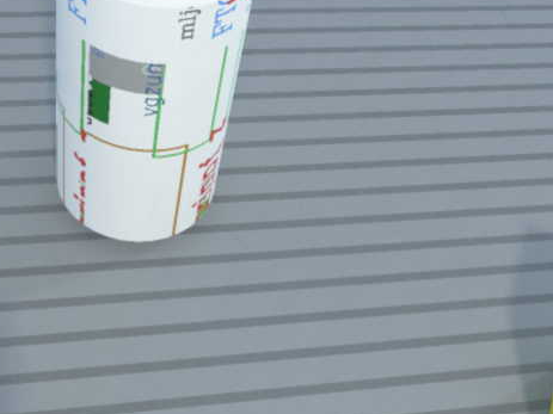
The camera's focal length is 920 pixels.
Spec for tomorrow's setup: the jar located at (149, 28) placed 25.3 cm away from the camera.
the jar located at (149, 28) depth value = 25.5 cm
